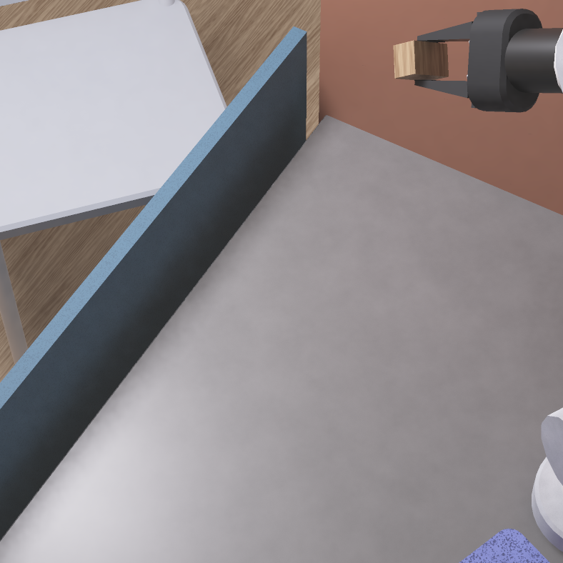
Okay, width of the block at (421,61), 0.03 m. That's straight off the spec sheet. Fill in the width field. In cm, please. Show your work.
Actual size = 3.0 cm (your figure)
So the width is 3.0 cm.
